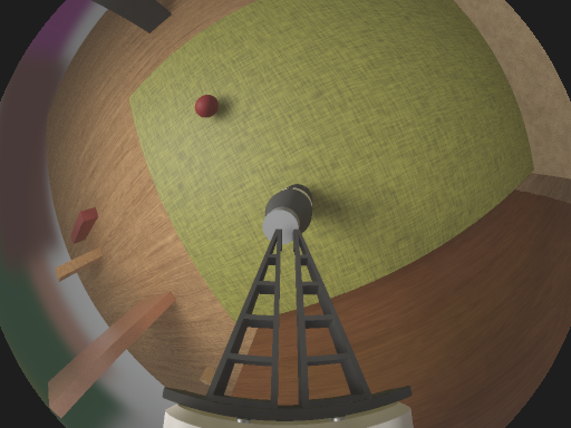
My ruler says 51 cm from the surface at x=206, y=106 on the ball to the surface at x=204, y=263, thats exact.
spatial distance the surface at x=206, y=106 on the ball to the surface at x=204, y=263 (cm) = 51
